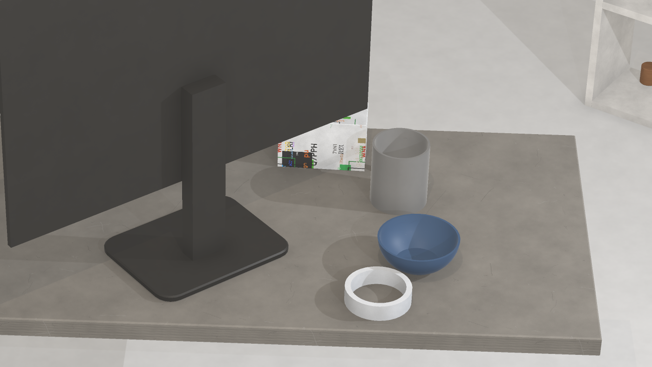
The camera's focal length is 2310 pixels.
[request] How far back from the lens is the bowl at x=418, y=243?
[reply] 3.25 metres.
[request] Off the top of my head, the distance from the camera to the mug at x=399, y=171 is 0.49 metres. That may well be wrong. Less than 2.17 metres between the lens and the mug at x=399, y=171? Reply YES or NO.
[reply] NO.
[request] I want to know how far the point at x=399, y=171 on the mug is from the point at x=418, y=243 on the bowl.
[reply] 0.11 metres.
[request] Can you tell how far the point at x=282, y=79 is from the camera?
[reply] 3.18 metres.
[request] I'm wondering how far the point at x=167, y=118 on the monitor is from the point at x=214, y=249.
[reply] 0.23 metres.
